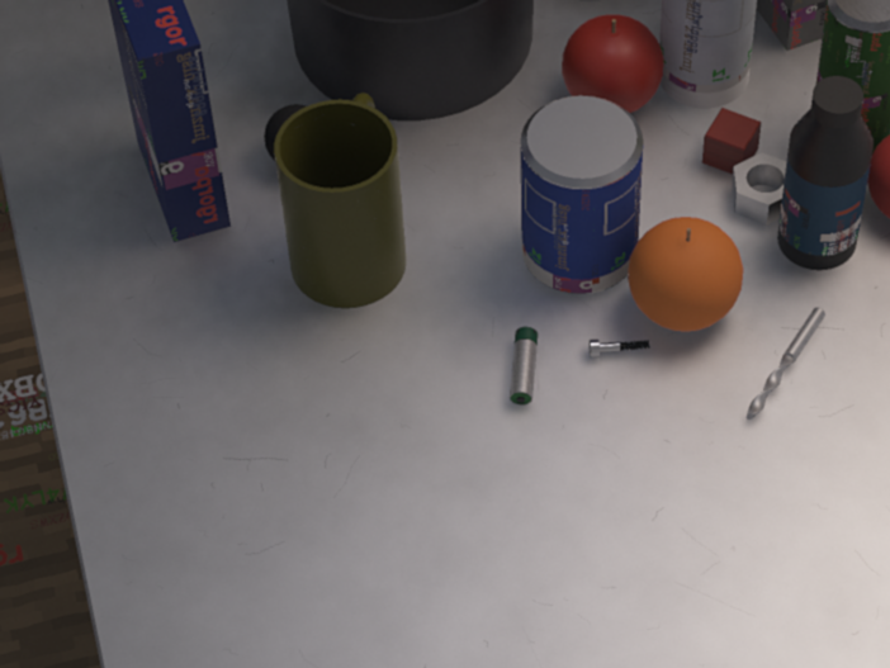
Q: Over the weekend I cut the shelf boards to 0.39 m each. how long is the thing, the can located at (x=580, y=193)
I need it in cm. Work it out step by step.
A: Depth ≈ 146.3 cm
Endpoints: (581, 96), (581, 293)
Apparent size = 293 − 96 = 197 px
Focal length ≈ 2380 px
Physical size = depth × apparent size / focal length = 146.3 × 197 / 2380 = 12.1 cm
